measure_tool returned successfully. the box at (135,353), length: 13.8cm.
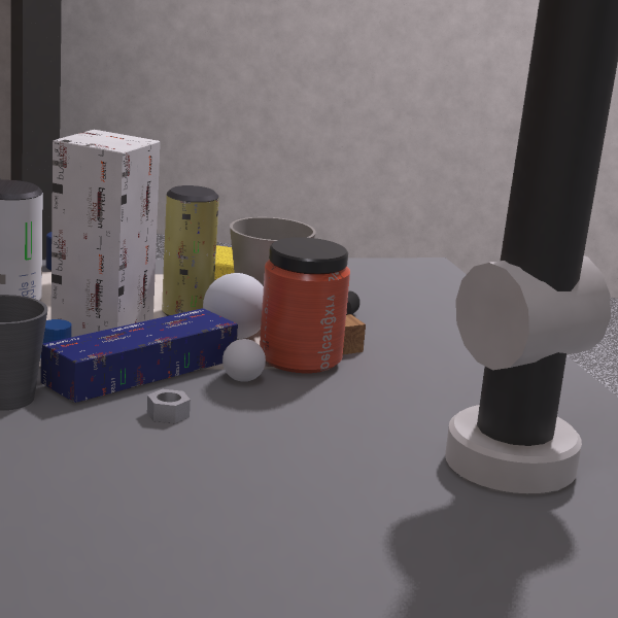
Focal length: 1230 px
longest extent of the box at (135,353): 13.8cm
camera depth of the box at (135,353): 80.5cm
